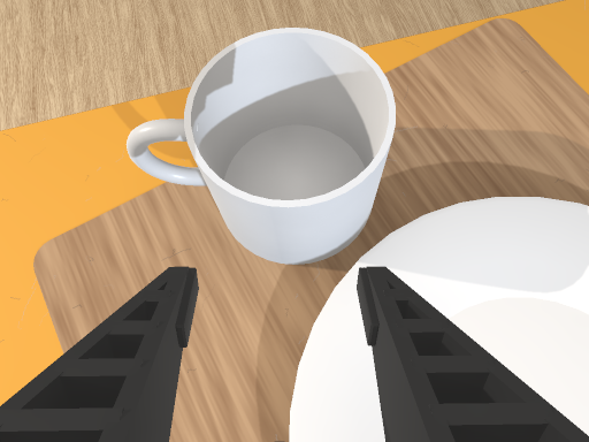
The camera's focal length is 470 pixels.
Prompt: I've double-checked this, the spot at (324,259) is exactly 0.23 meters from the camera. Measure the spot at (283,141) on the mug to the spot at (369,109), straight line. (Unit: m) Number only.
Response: 0.06

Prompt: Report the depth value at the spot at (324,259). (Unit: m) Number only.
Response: 0.23

